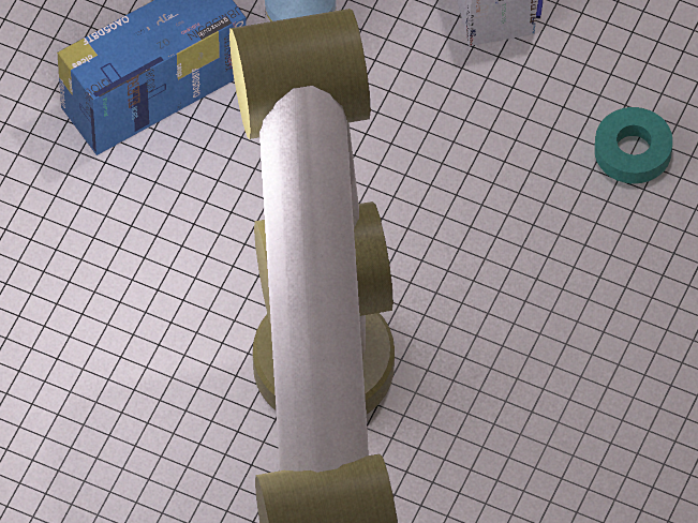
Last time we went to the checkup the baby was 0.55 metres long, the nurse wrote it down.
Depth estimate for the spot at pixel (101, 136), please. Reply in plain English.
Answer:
Maybe 5.1 metres.
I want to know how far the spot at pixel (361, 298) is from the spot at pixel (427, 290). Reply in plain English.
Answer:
Looks like 0.23 metres.
